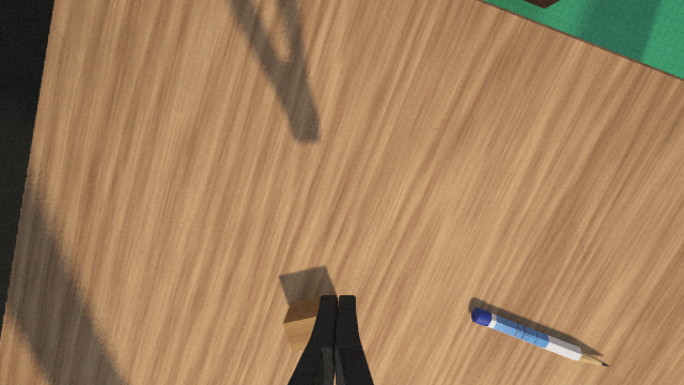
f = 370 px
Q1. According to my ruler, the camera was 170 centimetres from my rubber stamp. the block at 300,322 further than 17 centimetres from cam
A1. yes

